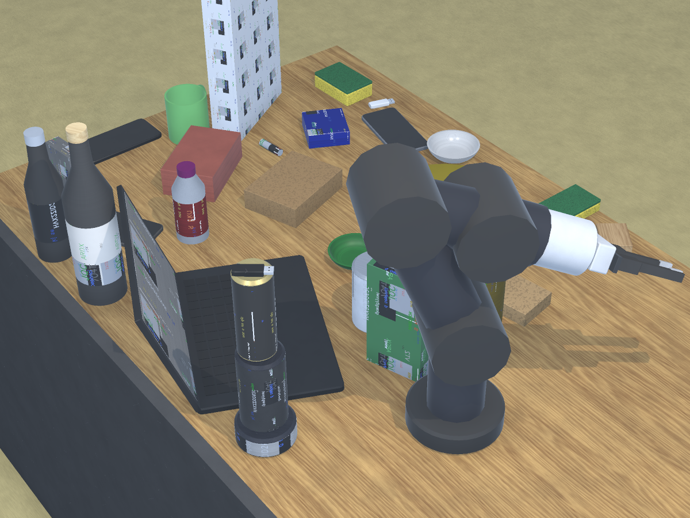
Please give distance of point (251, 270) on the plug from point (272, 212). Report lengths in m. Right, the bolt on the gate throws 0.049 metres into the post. 0.58
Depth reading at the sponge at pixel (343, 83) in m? 2.38
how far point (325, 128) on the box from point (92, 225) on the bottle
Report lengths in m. 0.58
